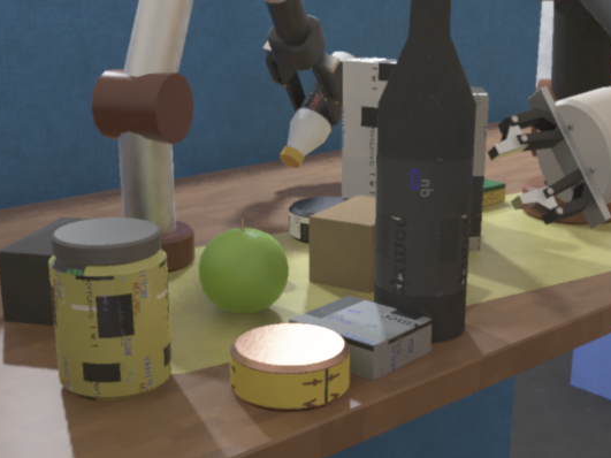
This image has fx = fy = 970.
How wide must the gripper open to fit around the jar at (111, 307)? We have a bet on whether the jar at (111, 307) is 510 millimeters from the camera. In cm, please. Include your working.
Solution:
Distance from the camera ≈ 67.9 cm
Edges: (53, 314), (168, 304)
Apparent size = √((168 - 53)² + (314 - 304)²) = 115 px
Real size = distance from the camera × apparent size / focal length = 67.9 × 115 / 970 = 8.1 cm
